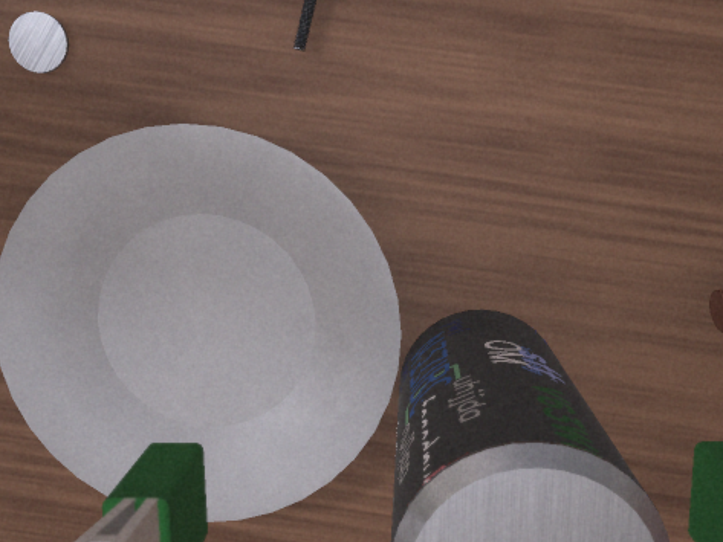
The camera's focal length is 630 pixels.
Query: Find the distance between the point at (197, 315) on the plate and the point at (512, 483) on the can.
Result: 16.2 centimeters
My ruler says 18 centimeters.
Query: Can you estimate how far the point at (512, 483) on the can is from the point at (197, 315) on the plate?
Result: 18 centimeters
